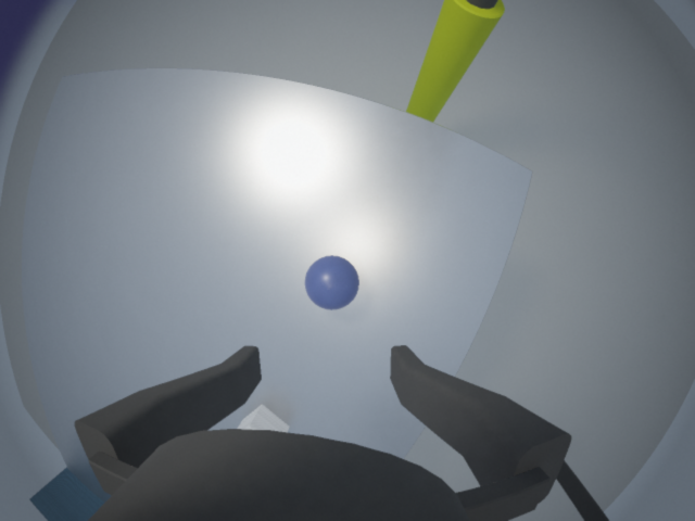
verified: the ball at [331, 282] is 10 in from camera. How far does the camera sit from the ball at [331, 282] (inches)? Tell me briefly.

Using the given value, 10 in.

